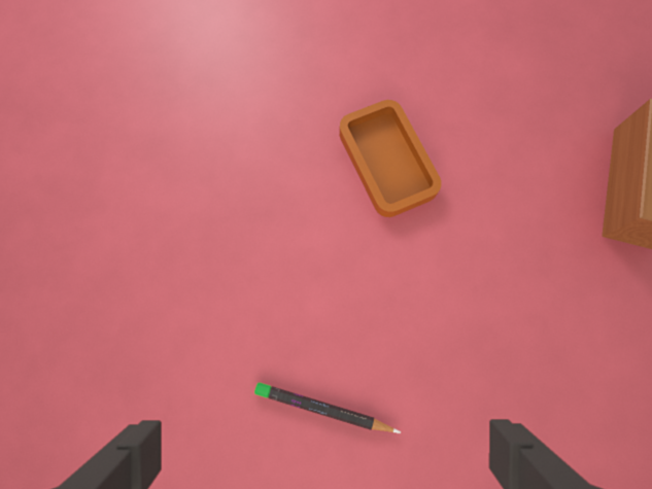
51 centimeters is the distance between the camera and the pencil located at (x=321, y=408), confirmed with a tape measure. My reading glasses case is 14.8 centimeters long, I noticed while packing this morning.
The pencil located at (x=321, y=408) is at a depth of 51 centimeters.
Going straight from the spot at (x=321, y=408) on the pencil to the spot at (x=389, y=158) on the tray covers 31.9 centimeters.
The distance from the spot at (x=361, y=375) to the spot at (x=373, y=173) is 25.1 centimeters.
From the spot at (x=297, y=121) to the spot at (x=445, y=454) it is 44.5 centimeters.
